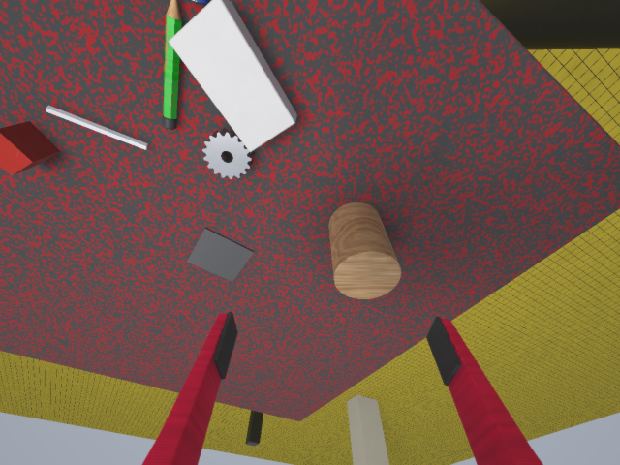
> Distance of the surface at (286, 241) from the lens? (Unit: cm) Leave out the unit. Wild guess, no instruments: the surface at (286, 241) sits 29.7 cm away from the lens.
30.4
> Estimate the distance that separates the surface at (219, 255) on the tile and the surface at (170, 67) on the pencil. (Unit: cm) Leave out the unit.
19.5
